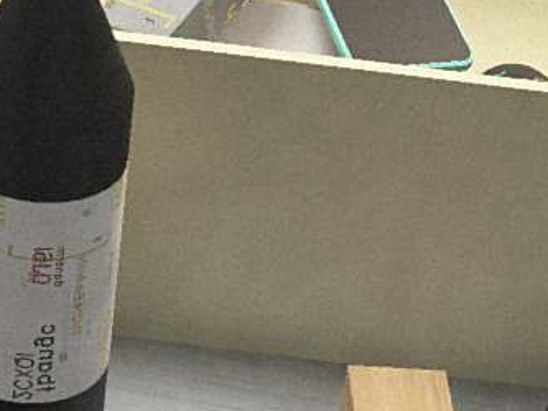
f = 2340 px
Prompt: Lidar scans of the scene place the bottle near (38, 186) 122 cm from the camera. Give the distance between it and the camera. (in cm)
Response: 122 cm

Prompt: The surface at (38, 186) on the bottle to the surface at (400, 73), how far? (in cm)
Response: roughly 23.2 cm

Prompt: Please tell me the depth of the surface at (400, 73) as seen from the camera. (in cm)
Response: roughly 132.9 cm

